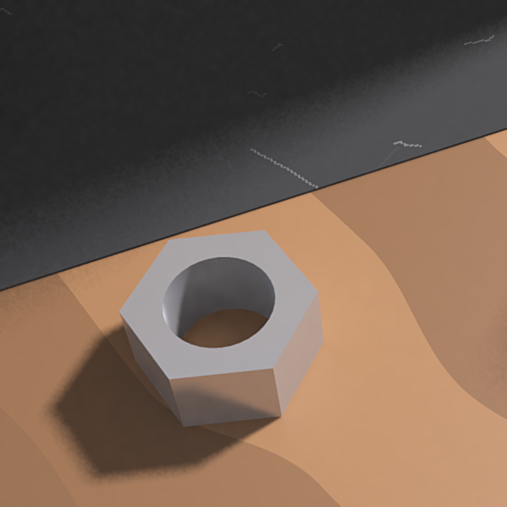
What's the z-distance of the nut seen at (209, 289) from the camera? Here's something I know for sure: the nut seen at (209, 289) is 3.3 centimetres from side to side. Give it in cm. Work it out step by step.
Physical size ≈ 3.3 cm (your figure)
Endpoints: (128, 338), (321, 317)
Size in pixels = √((321 - 128)² + (338 - 317)²) = 194 px
Focal length ≈ 1220 px
Depth = focal length × physical size / size in pixels = 1220 × 3.3 / 194 = 20.8 cm
